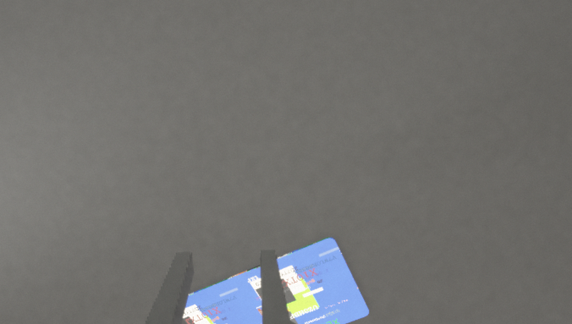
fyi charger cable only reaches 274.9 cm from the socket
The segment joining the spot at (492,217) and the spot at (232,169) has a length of 11.8 cm.
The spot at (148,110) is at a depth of 11.7 cm.
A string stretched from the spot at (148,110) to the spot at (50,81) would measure 3.5 cm.
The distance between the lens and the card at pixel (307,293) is 15.7 cm.
